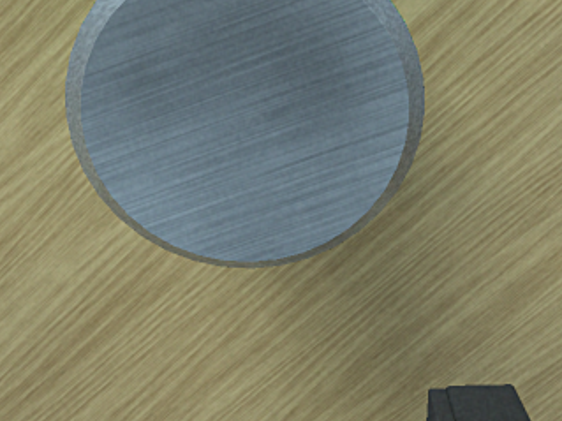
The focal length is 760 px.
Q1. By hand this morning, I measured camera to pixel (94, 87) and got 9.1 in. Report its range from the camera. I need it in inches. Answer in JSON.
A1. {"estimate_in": 9.1}

